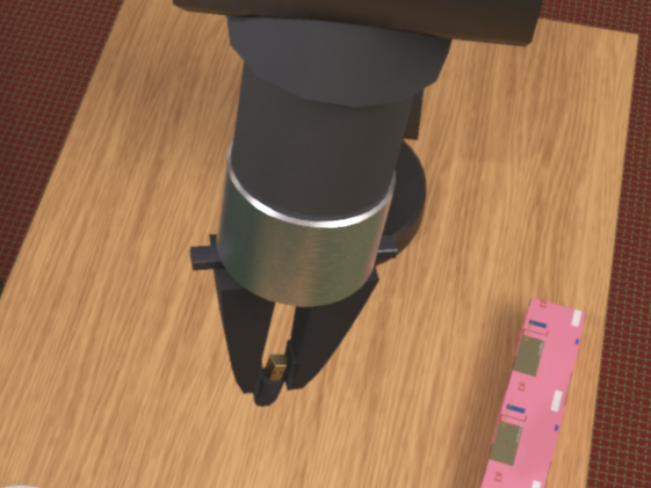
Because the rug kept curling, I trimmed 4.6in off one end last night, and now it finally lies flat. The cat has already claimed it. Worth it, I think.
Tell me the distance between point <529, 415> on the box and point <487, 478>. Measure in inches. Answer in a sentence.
In the real scene, point <529, 415> on the box and point <487, 478> are separated by 2.4in, point to point.
